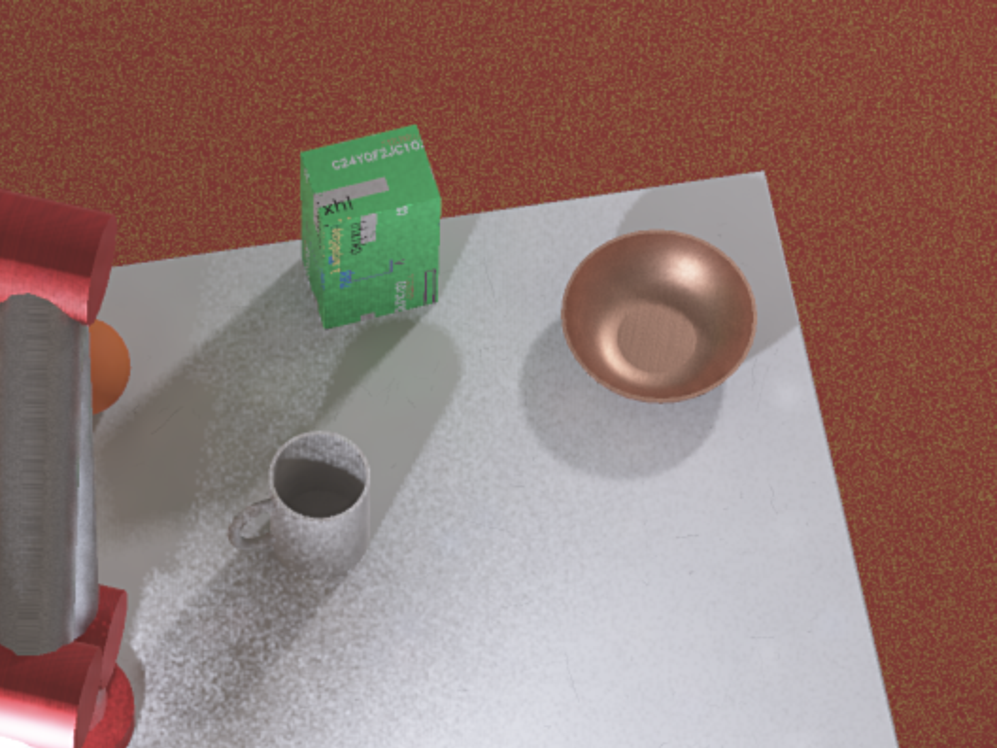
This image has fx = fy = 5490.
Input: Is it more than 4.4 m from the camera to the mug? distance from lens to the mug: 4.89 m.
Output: Yep
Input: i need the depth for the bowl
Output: Along the camera's viewing axis, the bowl is 4.97 m out.
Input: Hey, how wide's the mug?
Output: The true width of the mug is 0.1 m.
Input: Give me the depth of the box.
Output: The depth of the box is 4.83 m.
